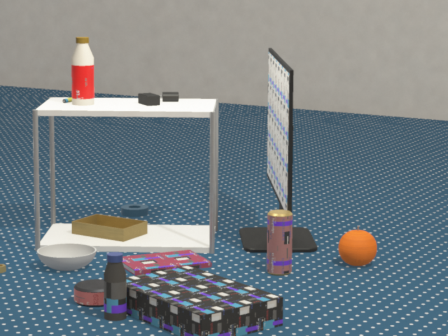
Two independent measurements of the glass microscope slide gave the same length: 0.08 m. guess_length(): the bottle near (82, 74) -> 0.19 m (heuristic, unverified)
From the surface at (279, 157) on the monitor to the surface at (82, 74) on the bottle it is 0.49 m.
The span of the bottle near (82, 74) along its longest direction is 0.16 m.
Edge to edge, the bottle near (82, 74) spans 0.05 m.
